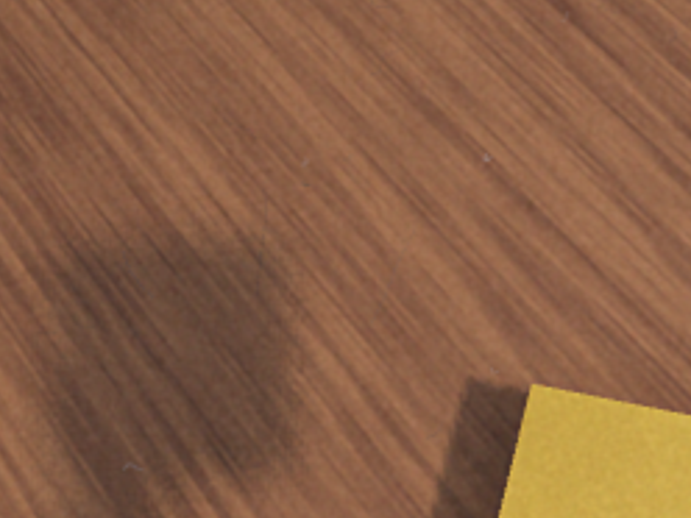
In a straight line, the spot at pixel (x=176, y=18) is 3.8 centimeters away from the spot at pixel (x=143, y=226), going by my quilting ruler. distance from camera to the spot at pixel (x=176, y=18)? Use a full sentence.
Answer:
The camera sees the spot at pixel (x=176, y=18) at a depth of 17.6 centimeters.
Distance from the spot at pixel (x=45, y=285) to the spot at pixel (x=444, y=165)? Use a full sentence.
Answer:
In the real scene, the spot at pixel (x=444, y=165) and the spot at pixel (x=45, y=285) are separated by 6.4 centimeters, point to point.
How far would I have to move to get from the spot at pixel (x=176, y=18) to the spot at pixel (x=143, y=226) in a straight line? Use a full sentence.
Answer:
Measured in 3D, the distance from the spot at pixel (x=176, y=18) to the spot at pixel (x=143, y=226) is 3.8 centimeters.
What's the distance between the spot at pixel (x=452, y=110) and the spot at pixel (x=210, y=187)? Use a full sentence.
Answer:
In the real scene, the spot at pixel (x=452, y=110) and the spot at pixel (x=210, y=187) are separated by 3.9 centimeters, point to point.
